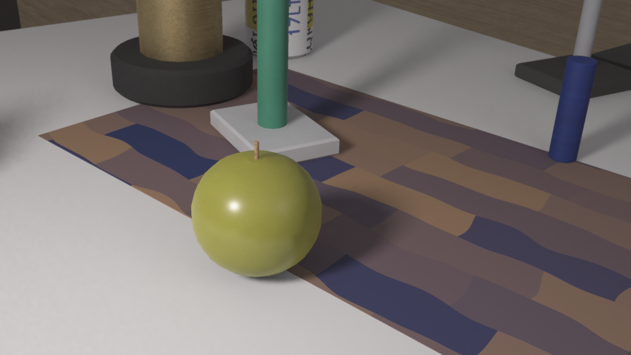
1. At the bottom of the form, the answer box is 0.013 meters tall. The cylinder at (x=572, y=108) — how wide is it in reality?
0.021 meters
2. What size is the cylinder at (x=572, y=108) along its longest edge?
0.082 meters
